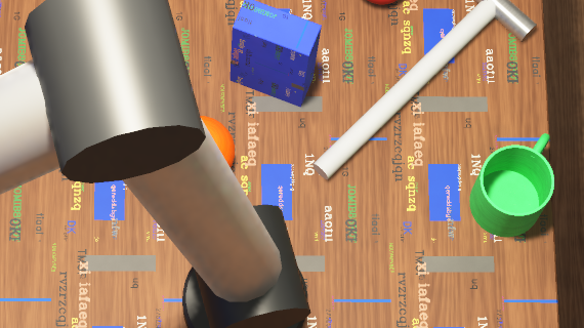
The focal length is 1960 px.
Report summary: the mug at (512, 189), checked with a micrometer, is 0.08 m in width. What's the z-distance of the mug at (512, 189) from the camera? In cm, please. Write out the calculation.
Actual size ≈ 8.0 cm (as stated)
Opposite edges: (482, 165), (548, 198)
Size in the image = √((548 − 482)² + (198 − 165)²) = 74 px
Depth = focal length × actual size / size in the image = 1960 × 8.0 / 74 = 211.9 cm
